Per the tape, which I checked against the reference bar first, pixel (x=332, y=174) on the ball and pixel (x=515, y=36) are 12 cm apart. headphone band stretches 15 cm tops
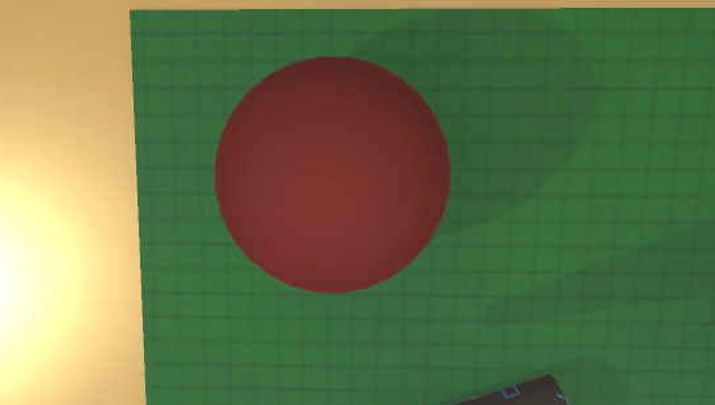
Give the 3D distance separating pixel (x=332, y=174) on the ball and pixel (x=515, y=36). 12 cm
